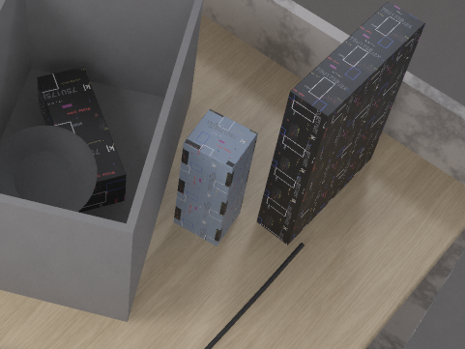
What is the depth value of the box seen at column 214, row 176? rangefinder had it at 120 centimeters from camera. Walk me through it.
Depth ~ 120.0 cm (from the question)
Answer: 120.0 cm
